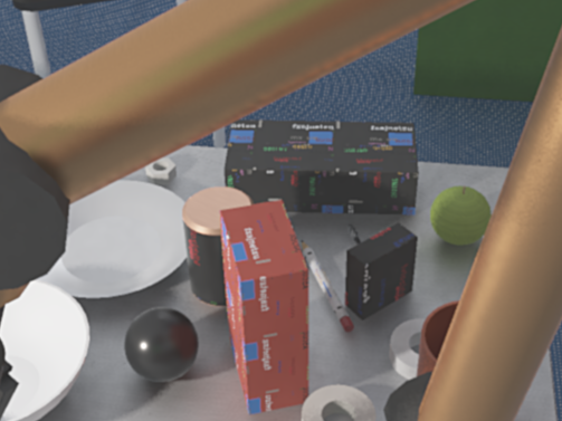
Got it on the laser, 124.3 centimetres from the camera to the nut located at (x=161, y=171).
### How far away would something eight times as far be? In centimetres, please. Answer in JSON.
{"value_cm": 994.4}

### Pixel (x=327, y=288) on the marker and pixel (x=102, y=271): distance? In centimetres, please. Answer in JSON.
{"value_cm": 27.3}

